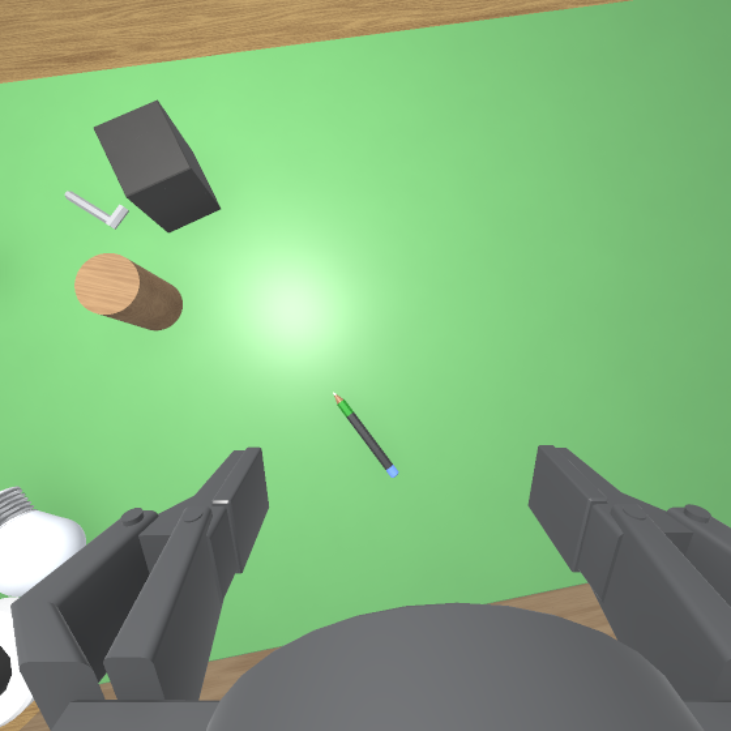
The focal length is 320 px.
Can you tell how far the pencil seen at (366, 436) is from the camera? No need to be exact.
29cm
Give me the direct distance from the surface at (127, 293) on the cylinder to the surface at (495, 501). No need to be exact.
35cm
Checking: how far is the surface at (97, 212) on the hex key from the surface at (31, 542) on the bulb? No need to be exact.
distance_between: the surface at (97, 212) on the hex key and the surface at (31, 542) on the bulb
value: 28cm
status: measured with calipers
28cm
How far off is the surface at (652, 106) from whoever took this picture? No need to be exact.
33cm
